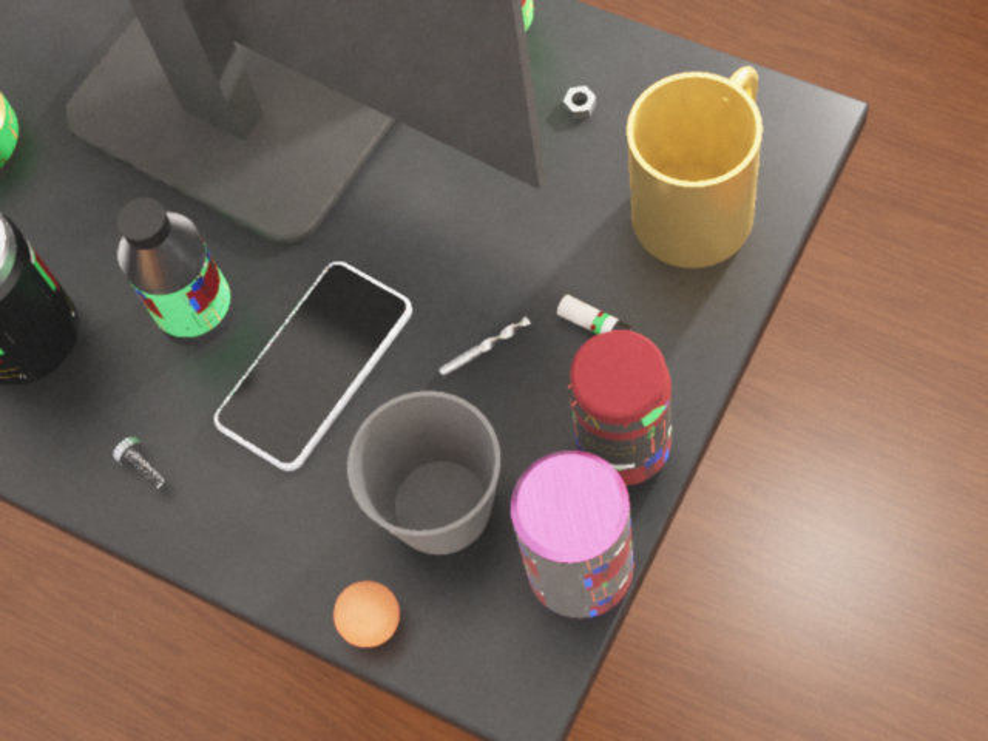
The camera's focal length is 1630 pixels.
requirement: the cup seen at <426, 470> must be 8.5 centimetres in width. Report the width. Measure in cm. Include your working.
Depth ≈ 97.4 cm
Opposite edges: (362, 423), (490, 507)
Span in the image = √((490 − 362)² + (507 − 423)²) = 153 px
Real span = depth × span in the image / focal length = 97.4 × 153 / 1630 = 9.1 cm
